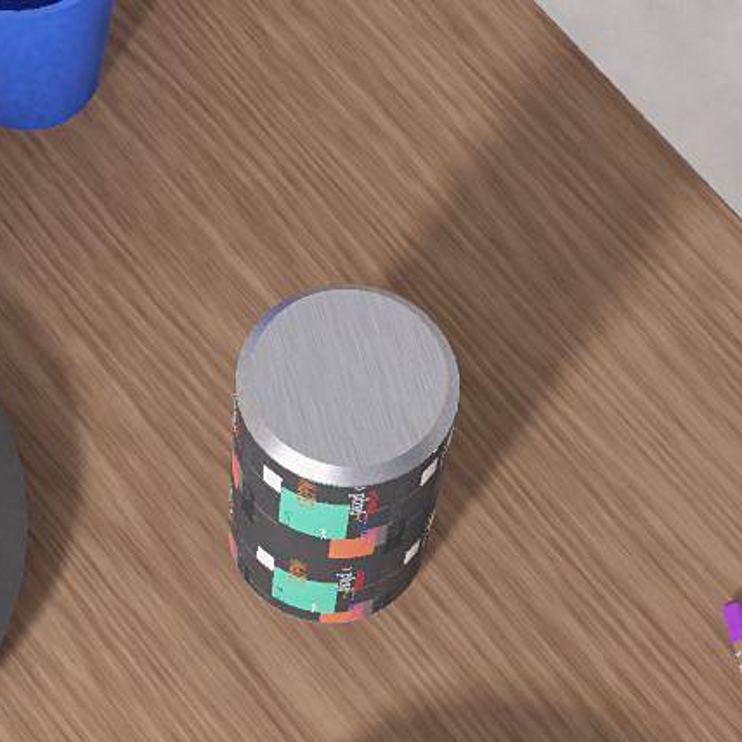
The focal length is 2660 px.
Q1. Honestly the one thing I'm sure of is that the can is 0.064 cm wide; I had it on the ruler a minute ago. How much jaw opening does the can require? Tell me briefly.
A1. That 0.064 cm doesn't fit this picture. I'd estimate 0.064 m.

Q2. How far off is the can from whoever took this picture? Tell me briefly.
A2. Its depth is about 0.77 m.

